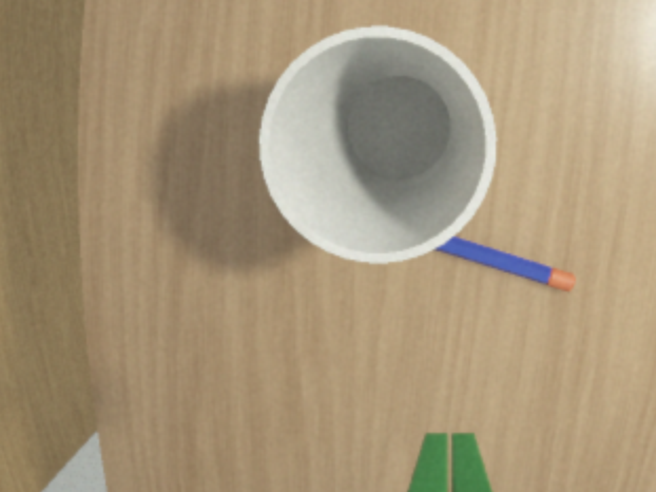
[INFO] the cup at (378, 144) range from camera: 29 cm.
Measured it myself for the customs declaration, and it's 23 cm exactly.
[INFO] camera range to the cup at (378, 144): 23 cm.
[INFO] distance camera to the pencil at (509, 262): 23 cm.
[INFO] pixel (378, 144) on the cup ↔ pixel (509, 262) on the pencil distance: 6 cm.
